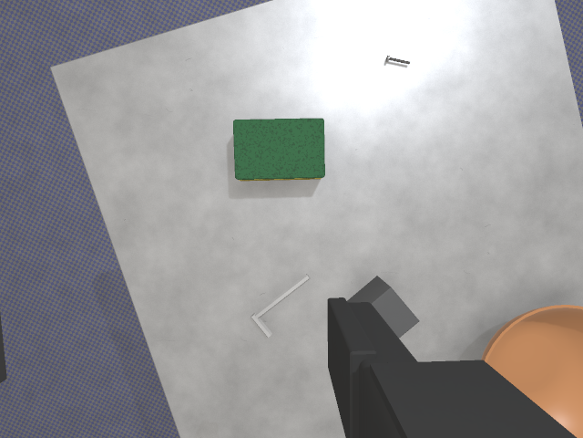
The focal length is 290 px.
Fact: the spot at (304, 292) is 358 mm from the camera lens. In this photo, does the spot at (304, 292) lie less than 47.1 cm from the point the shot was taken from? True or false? True.
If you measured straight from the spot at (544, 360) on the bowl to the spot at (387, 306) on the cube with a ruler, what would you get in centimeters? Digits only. 23.9
